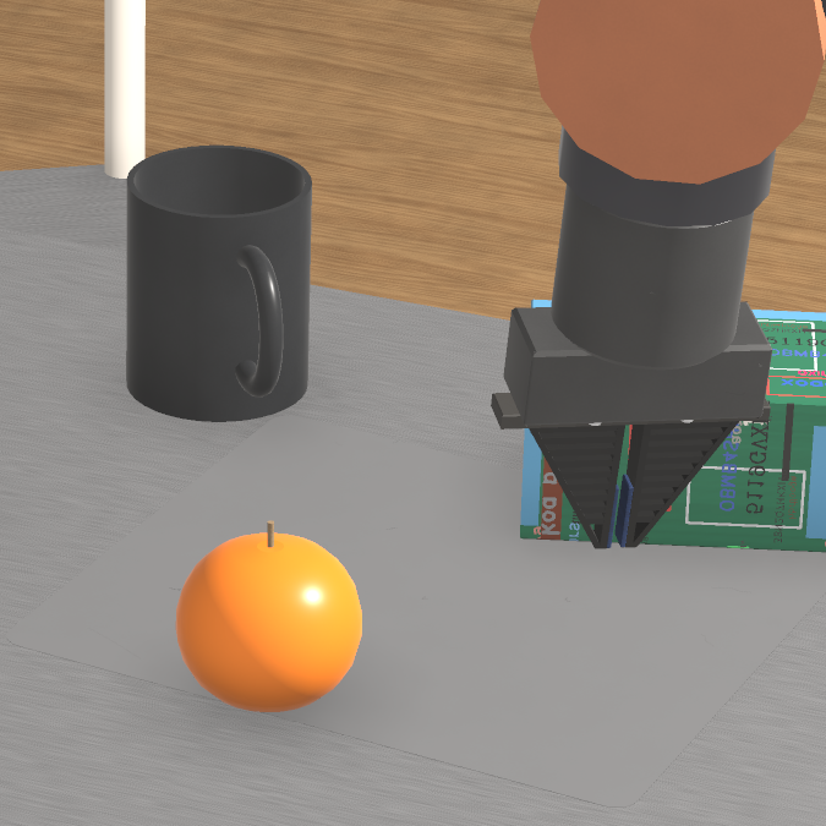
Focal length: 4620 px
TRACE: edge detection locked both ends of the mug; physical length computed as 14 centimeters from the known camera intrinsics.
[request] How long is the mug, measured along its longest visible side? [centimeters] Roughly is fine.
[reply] 14 centimeters, going by the figure you gave.
